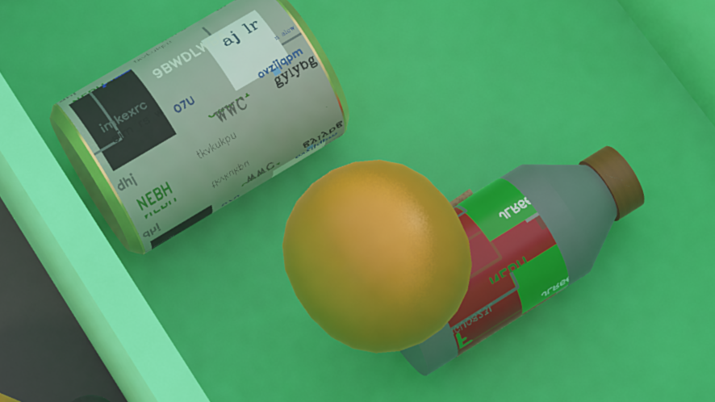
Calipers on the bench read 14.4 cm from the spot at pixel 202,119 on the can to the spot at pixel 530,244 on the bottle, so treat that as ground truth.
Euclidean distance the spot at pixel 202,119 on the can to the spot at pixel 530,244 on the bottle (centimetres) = 14.4
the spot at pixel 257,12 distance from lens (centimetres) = 79.9
